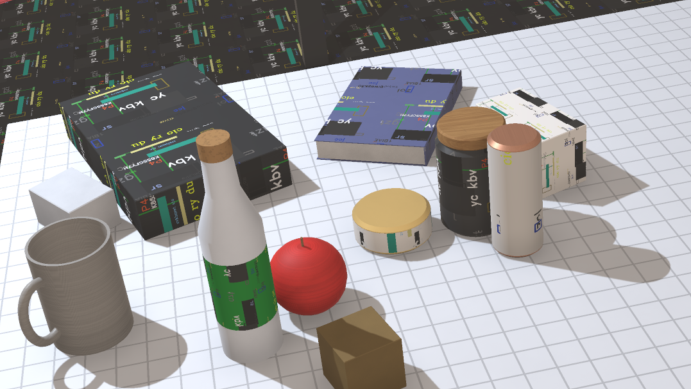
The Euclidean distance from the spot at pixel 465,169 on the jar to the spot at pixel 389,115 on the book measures 0.264 meters.
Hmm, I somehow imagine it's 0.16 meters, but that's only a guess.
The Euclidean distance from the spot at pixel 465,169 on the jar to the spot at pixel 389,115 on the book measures 0.264 meters.
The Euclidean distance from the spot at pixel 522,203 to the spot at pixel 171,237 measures 0.404 meters.
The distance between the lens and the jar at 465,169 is 1.142 meters.
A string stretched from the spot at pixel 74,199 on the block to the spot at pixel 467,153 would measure 0.454 meters.
